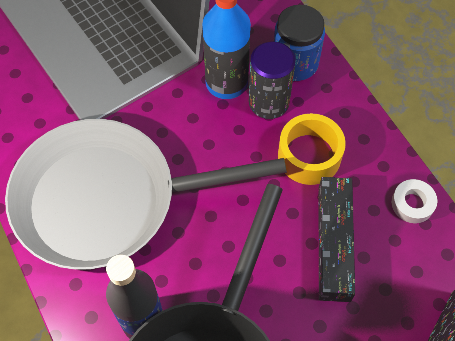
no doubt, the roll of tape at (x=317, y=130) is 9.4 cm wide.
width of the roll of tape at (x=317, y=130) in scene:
9.4 cm
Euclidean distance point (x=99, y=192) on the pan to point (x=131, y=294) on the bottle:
28.4 cm
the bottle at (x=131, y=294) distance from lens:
79.7 cm
